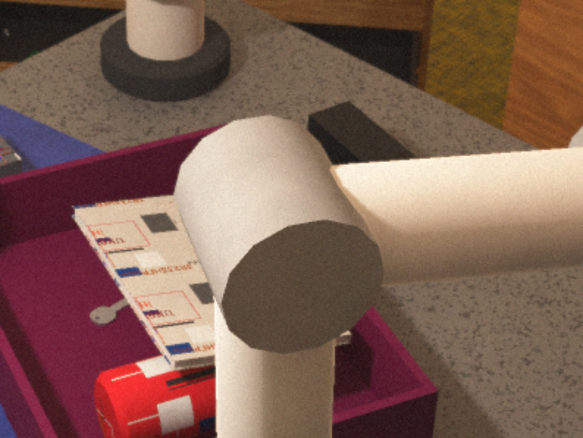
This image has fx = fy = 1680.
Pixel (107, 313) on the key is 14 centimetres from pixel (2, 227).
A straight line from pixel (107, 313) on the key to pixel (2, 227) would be 14 centimetres long.
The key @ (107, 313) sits 146 centimetres from the camera.
